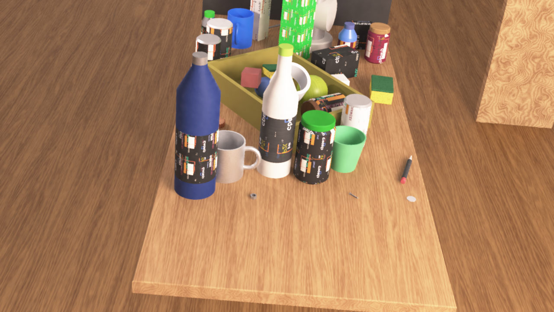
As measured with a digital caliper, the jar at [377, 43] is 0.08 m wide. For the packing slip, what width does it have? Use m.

0.08 m

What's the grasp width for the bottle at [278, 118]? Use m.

0.09 m

